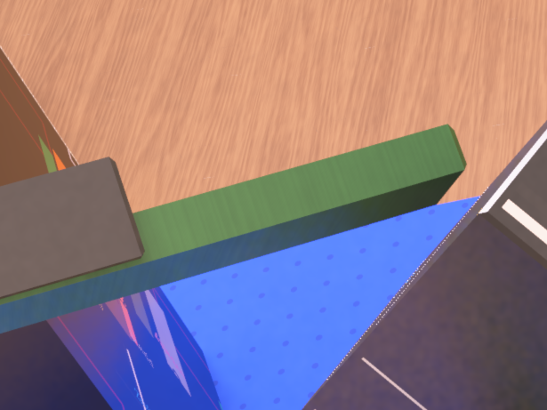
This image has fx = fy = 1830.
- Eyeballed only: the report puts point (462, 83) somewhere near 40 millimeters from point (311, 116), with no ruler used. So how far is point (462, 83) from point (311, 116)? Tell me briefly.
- My estimate is 201 millimeters.
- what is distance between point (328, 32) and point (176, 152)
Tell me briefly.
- Estimated: 261 millimeters.
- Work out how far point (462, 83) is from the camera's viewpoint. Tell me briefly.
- Somewhere near 2246 millimeters.
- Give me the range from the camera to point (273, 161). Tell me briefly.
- Approximately 2287 millimeters.
